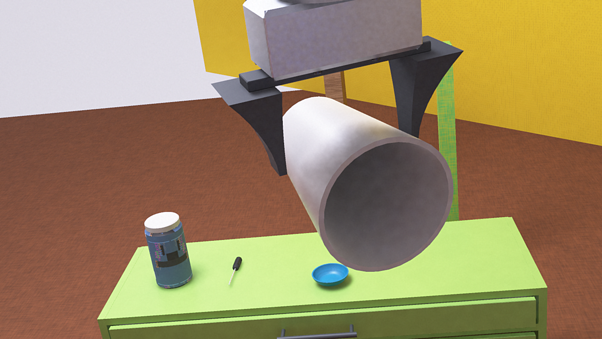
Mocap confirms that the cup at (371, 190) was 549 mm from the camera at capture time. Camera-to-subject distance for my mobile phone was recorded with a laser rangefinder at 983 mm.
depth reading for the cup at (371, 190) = 549 mm
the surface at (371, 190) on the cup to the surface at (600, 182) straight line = 3251 mm
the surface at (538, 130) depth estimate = 4156 mm
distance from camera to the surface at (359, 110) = 5021 mm
